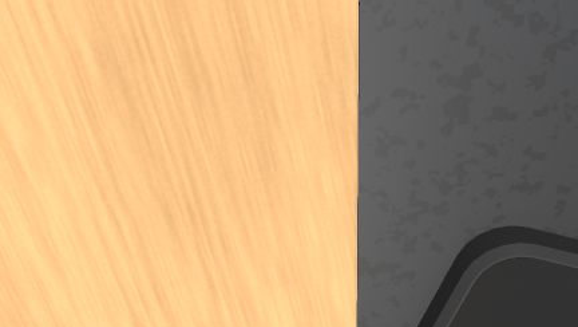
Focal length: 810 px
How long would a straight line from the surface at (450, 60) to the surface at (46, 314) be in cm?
Going straight from the surface at (450, 60) to the surface at (46, 314) covers 9.4 centimetres.
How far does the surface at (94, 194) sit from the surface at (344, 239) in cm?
From the surface at (344, 239) to the surface at (94, 194) it is 4.8 centimetres.
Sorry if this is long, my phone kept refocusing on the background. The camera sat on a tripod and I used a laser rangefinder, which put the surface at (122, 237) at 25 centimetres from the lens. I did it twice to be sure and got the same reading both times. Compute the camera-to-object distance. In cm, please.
The surface at (122, 237) sits 25 centimetres from the camera.
